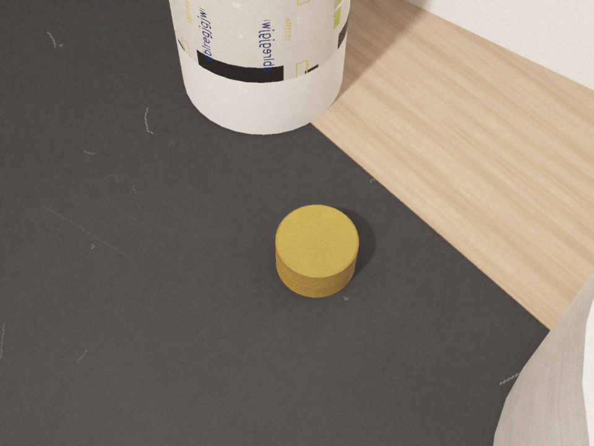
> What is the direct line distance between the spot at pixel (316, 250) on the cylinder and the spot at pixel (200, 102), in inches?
4.4
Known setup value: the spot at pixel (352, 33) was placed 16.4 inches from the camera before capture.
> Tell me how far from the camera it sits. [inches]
16.4
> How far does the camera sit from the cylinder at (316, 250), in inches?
12.6
